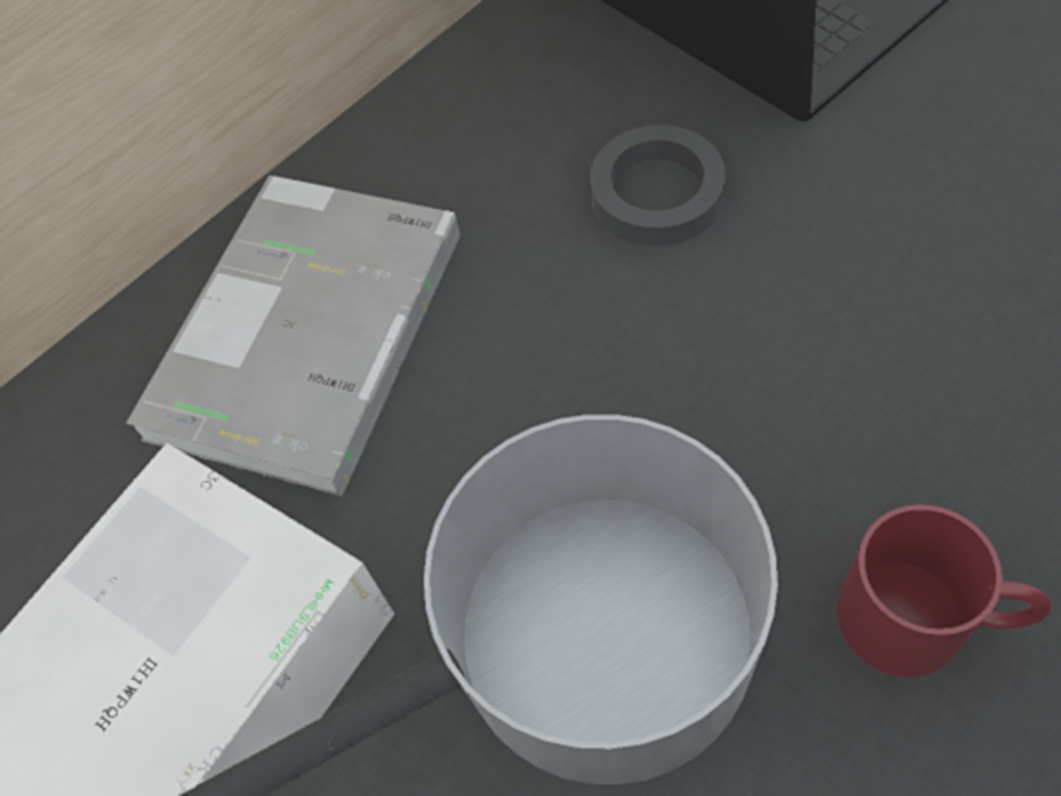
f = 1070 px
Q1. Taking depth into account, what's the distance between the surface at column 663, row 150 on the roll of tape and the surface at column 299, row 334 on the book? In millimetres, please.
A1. Approximately 340 mm.

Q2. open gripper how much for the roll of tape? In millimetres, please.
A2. Approximately 108 mm.

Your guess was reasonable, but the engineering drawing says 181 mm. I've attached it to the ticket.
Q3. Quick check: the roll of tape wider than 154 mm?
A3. Yep.

